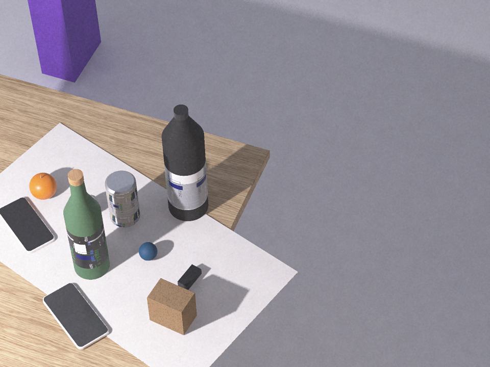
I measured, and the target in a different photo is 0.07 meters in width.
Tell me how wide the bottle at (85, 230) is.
0.08 meters.
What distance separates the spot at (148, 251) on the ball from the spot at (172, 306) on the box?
0.19 meters.
